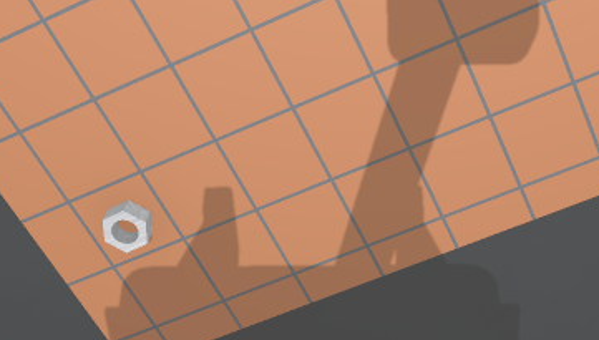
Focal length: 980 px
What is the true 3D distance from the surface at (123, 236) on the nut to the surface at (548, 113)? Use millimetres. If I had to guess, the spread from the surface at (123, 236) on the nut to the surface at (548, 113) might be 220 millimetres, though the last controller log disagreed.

200 millimetres.

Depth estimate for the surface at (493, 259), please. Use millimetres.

453 millimetres.

